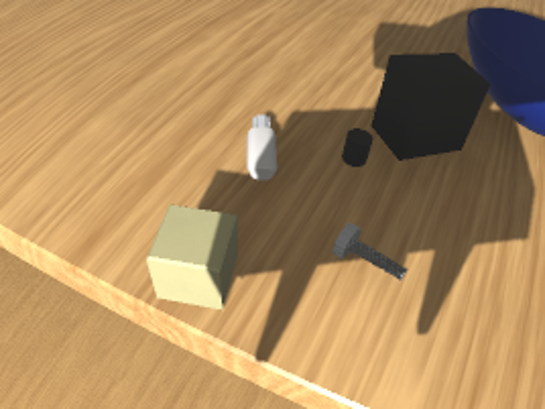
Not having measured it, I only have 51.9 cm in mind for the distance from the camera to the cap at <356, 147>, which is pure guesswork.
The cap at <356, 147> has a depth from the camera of 29.3 cm.
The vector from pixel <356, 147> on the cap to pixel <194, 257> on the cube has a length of 13.8 cm.
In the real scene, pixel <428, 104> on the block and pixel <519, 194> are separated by 9.7 cm, point to point.
